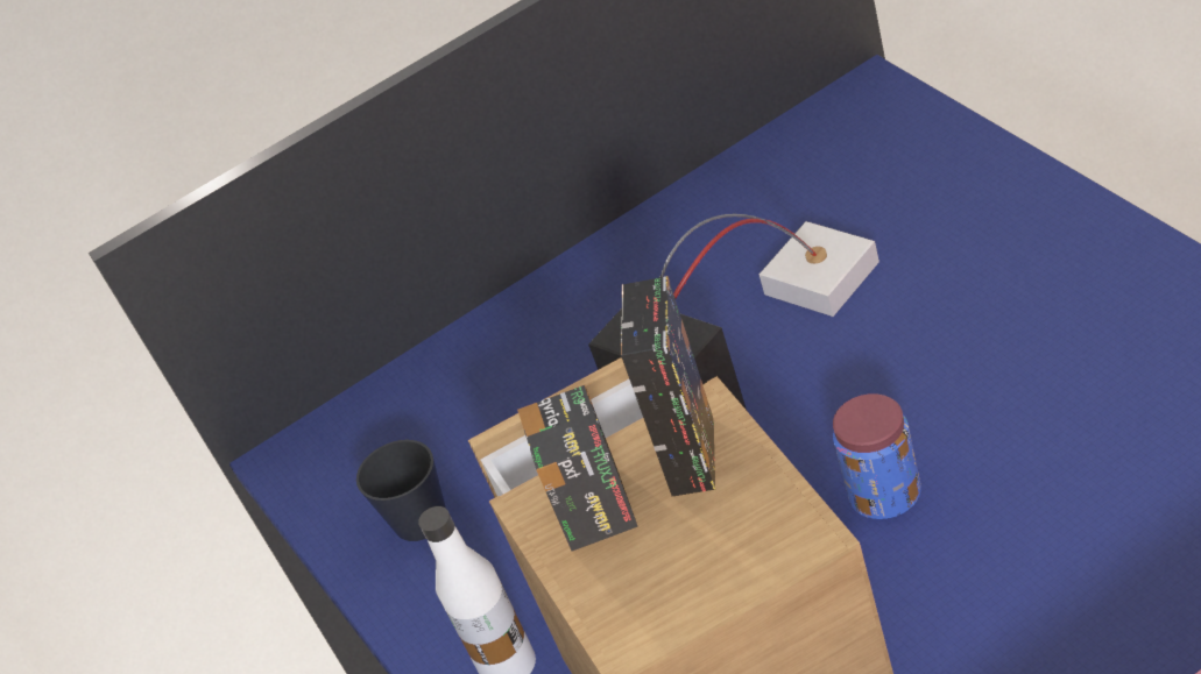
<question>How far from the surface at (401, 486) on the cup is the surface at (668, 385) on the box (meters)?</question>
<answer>0.6 m</answer>
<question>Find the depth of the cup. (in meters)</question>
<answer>2.07 m</answer>
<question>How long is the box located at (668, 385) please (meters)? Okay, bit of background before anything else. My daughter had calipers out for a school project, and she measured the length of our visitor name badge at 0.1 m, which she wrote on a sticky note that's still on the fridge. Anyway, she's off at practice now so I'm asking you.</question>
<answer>0.2 m</answer>
